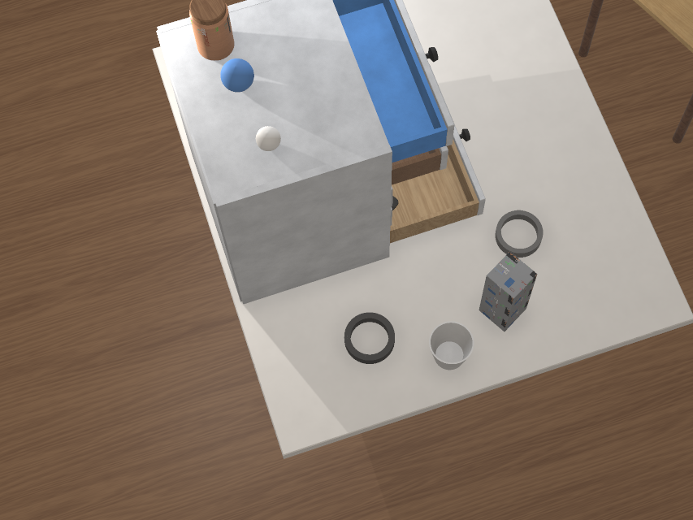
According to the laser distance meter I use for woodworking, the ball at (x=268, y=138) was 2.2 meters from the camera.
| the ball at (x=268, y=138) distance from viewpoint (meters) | 2.2 |
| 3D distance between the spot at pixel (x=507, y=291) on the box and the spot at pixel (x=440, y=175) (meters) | 0.4 |
